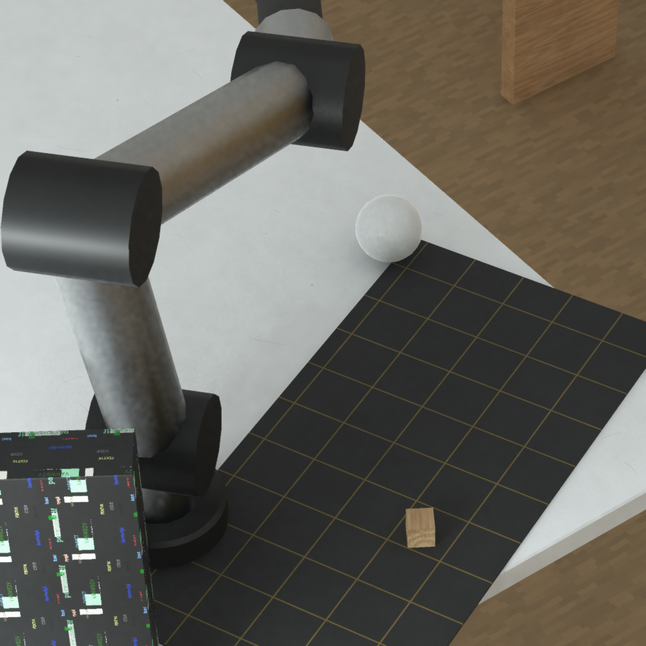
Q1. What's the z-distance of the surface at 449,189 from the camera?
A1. 4.19 m.

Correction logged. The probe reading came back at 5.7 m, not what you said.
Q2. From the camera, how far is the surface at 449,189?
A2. 5.7 m.

